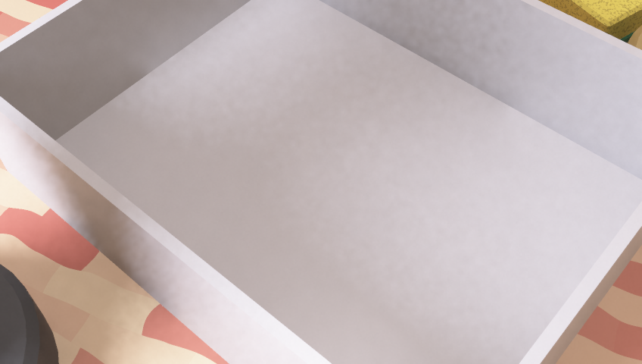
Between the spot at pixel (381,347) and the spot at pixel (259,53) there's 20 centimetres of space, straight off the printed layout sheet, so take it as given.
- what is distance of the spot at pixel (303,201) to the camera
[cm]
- The spot at pixel (303,201) is at a depth of 38.9 centimetres.
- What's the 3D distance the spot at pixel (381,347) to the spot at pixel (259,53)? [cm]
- The segment joining the spot at pixel (381,347) and the spot at pixel (259,53) has a length of 20 centimetres.
